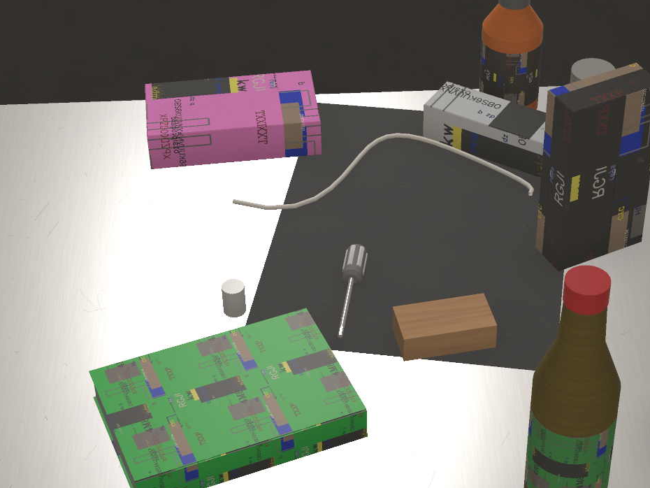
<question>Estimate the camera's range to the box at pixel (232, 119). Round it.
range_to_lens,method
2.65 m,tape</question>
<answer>2.65 m</answer>
